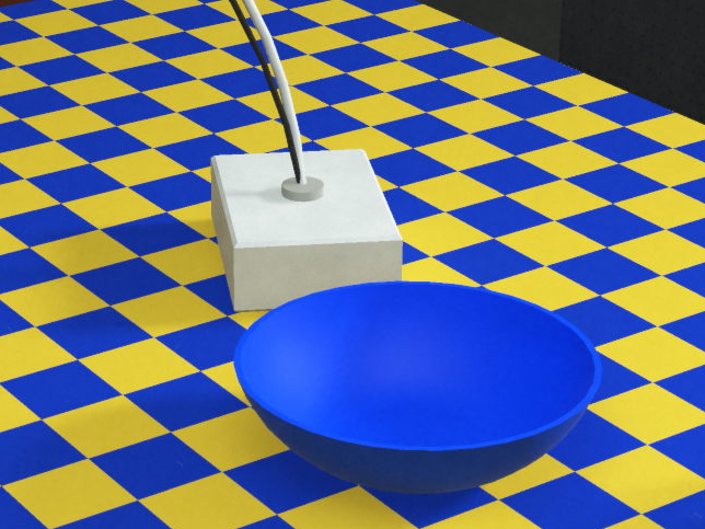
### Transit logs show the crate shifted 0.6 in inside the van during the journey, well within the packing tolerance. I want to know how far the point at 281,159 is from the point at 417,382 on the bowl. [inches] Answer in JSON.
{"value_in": 8.1}

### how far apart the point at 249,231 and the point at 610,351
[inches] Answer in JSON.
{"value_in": 7.2}

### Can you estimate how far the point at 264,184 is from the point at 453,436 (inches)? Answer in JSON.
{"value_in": 8.7}

